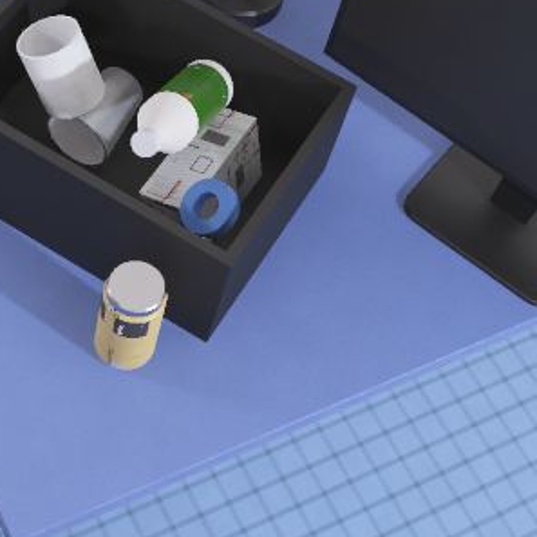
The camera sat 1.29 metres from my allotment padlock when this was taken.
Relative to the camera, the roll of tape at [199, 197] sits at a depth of 1.43 metres.
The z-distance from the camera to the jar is 1.35 metres.
